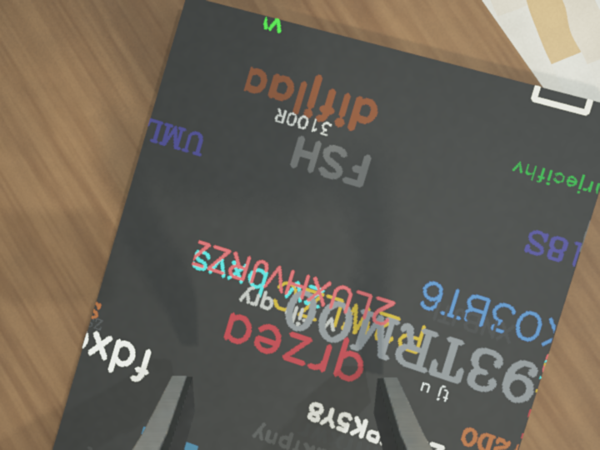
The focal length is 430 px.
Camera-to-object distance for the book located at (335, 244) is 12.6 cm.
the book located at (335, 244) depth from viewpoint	12.6 cm.
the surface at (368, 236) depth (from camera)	12.5 cm.
